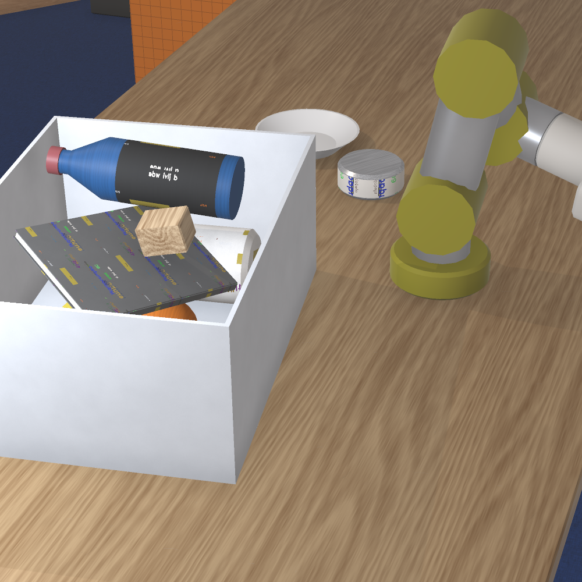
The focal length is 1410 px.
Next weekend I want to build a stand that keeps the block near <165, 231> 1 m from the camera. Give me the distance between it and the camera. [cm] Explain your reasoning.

Real size ≈ 6.0 cm
Edges: (136, 234), (194, 228)
Size in pixels = √((194 − 136)² + (234 − 228)²) = 58 px
Distance = focal length × real size / size in pixels = 1410 × 6.0 / 58 = 145.9 cm
